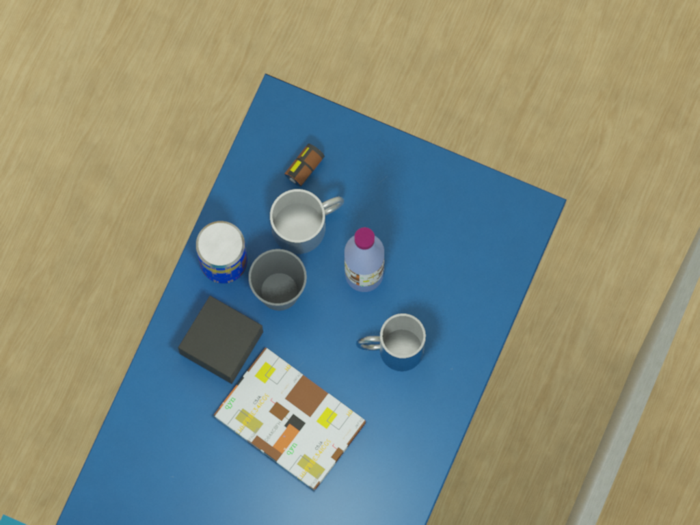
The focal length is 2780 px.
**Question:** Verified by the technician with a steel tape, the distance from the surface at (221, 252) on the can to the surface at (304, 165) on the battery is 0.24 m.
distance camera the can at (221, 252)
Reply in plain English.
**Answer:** The camera is 4.7 m from the can at (221, 252).

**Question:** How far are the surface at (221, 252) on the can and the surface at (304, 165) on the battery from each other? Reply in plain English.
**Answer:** You said it's 0.24 m.

